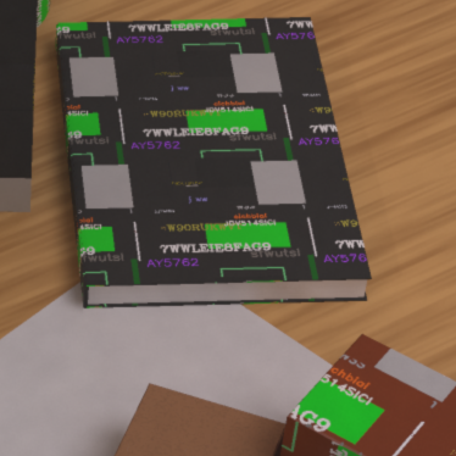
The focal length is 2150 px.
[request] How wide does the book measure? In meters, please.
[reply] 0.153 m
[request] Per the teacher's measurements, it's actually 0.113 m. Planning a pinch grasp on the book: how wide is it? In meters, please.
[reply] 0.113 m
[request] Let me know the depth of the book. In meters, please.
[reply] 0.88 m
